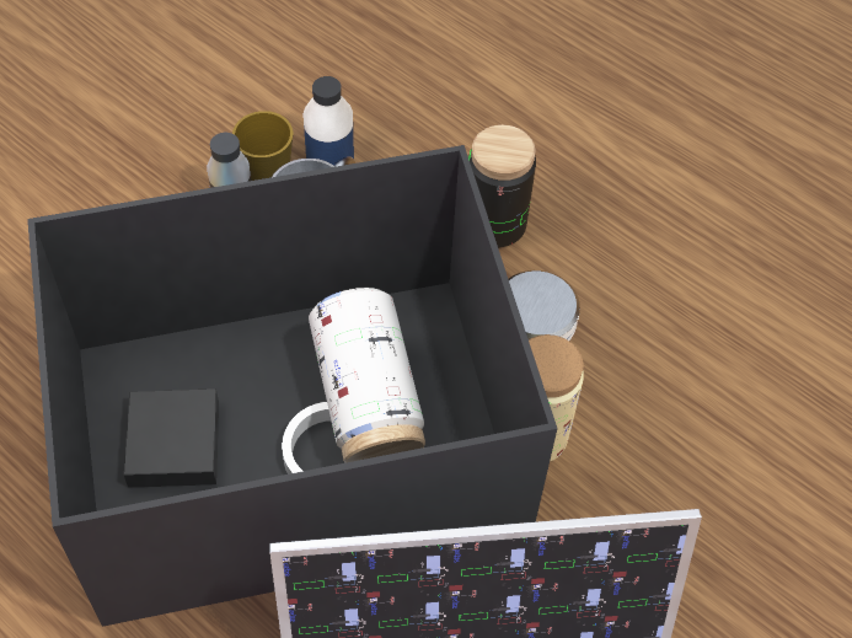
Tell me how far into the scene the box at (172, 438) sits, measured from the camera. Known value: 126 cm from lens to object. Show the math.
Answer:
Distance ≈ 126.0 cm (from the question)
No estimate is needed, so the answer is 126.0 cm.
